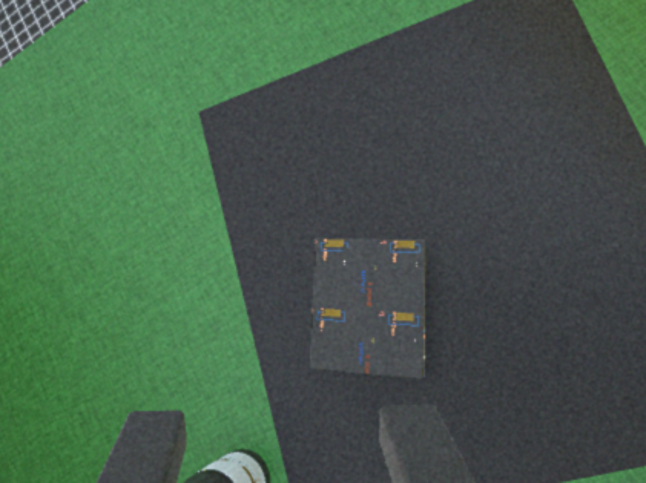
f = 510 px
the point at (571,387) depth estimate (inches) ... 16.1
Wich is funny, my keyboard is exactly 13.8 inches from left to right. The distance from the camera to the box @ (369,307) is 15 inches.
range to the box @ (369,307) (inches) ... 15
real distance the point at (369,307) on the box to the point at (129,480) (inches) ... 12.1
